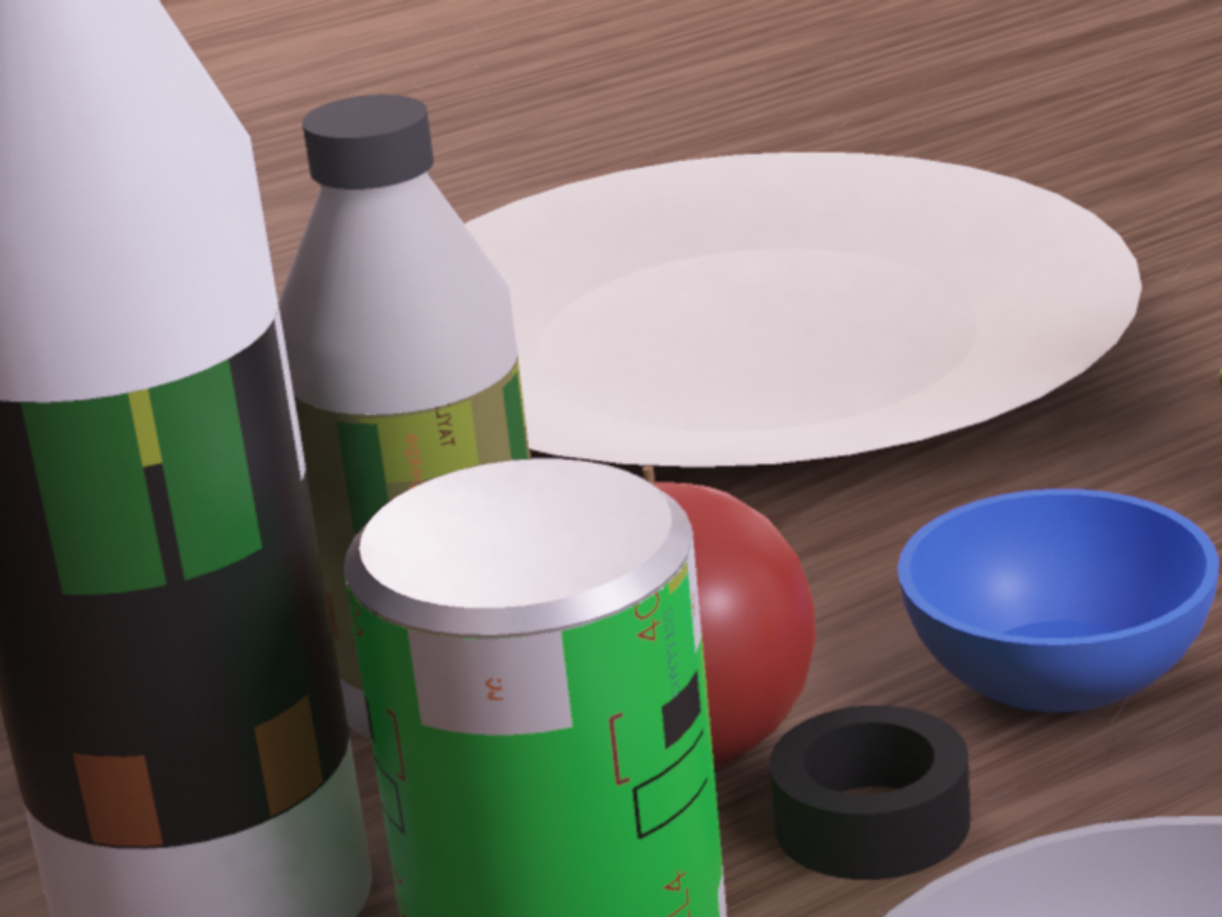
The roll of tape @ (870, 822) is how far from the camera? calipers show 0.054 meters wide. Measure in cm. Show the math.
Real size = 5.4 cm (your figure)
Edge pixels: (772, 792), (969, 792)
Size in the image = 969 - 772 = 197 px
Focal length ~ 2780 px
Depth = focal length * real size / size in the image = 2780 * 5.4 / 197 = 76.2 cm
